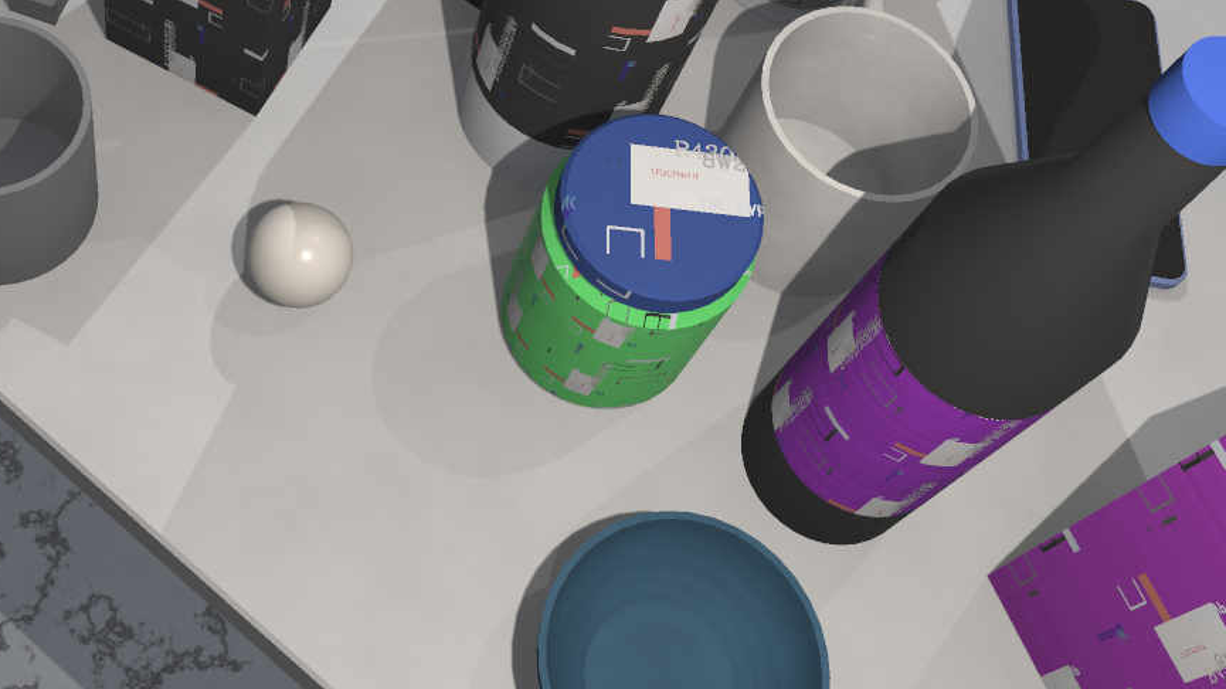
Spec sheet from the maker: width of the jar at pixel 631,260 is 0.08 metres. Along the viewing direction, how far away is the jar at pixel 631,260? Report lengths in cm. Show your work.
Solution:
Actual size ≈ 8.0 cm (from the question)
Opposite edges: (541, 195), (715, 325)
Apparent size = √((715 - 541)² + (325 - 195)²) = 217 px
Focal length ≈ 1630 px
Distance from the camera = focal length · actual size / apparent size = 1630 · 8.0 / 217 = 60.1 cm
